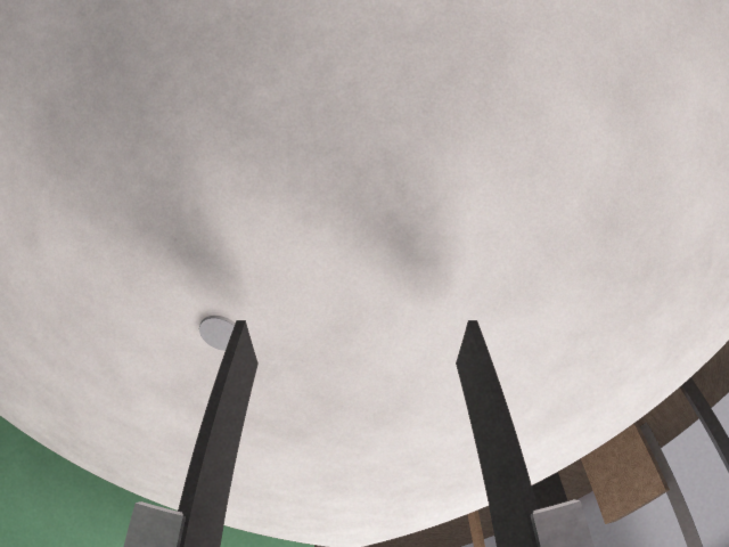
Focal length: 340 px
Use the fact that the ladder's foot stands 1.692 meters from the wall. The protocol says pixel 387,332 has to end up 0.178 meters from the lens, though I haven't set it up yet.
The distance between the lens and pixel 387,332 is 0.144 meters.
